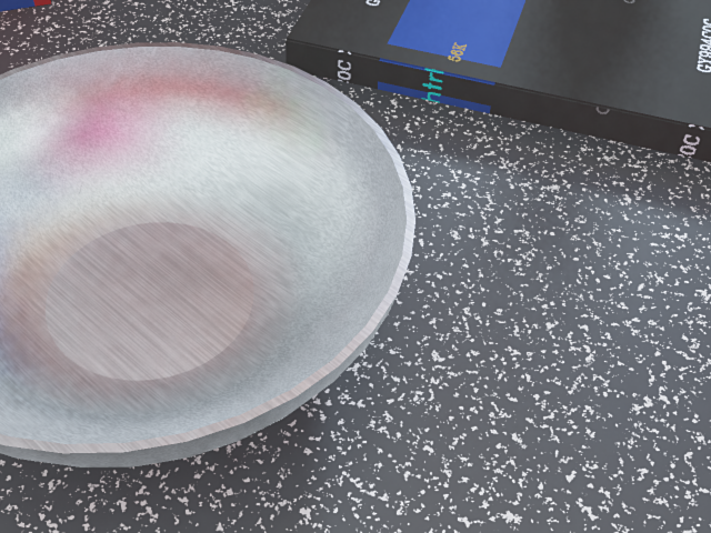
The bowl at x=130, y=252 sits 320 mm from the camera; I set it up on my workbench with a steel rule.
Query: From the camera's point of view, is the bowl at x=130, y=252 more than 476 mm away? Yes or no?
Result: no
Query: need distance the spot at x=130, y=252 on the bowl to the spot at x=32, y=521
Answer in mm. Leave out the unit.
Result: 98
